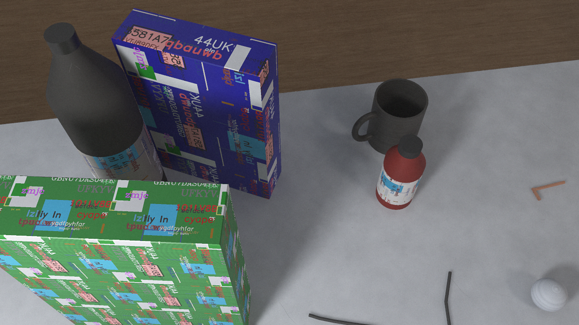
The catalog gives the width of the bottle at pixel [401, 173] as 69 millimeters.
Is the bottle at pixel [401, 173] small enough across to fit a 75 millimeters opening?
yes

